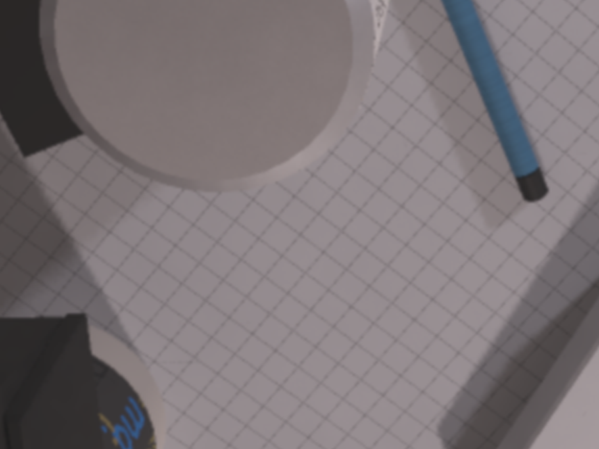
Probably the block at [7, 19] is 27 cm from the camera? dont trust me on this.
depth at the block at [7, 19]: 37 cm
